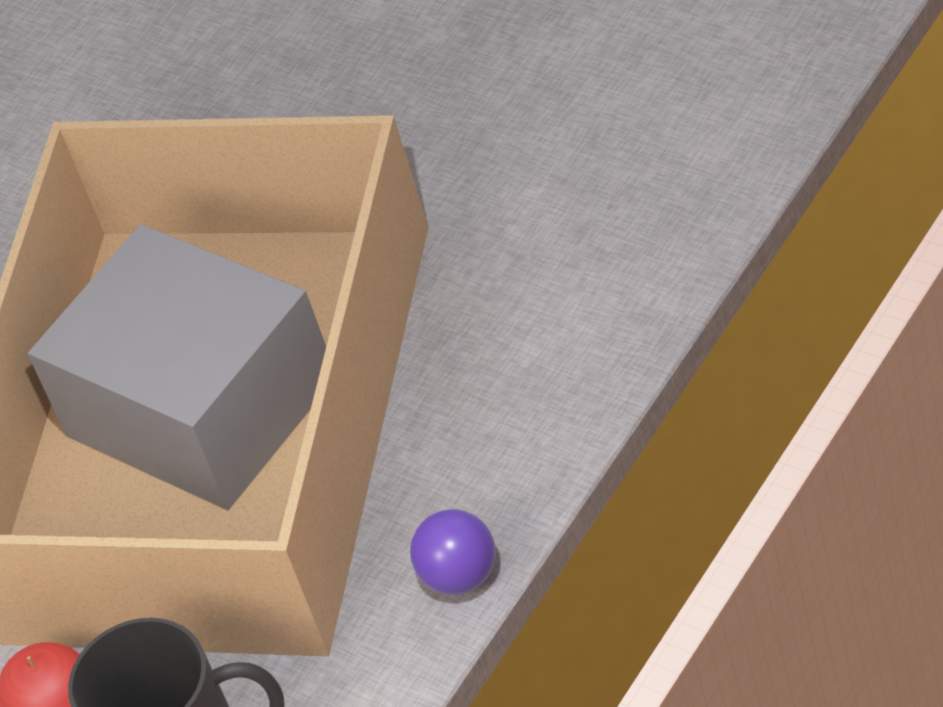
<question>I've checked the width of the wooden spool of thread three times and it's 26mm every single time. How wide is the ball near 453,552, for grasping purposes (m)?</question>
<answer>0.06</answer>
